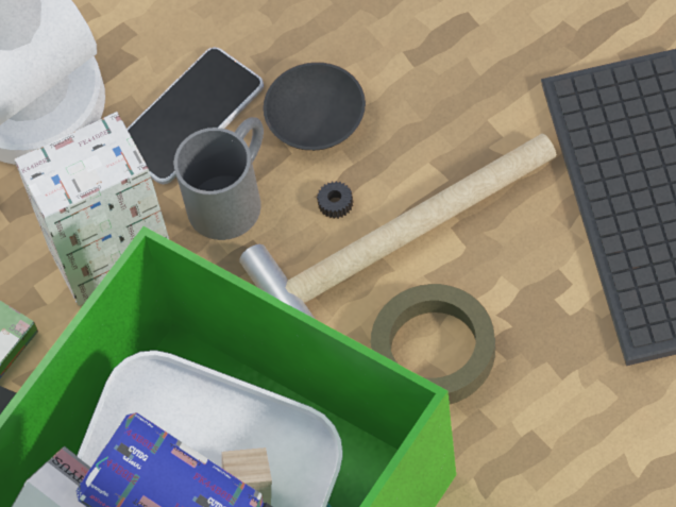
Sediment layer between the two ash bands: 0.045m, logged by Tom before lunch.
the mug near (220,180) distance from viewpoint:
2.3m.
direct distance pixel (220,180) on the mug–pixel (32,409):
0.3m.
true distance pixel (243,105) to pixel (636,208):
0.4m.
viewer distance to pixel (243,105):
2.3m.
